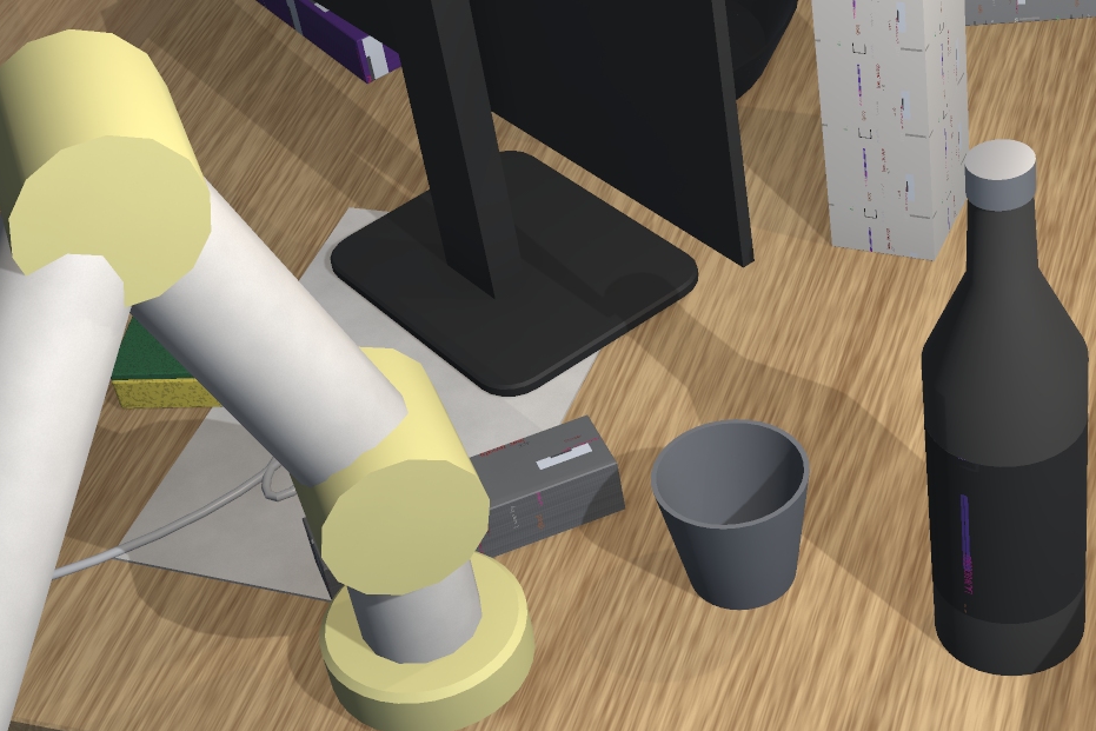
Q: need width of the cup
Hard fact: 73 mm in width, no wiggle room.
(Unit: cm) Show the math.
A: Actual span = 7.3 cm (given)
So the width is 7.3 cm.
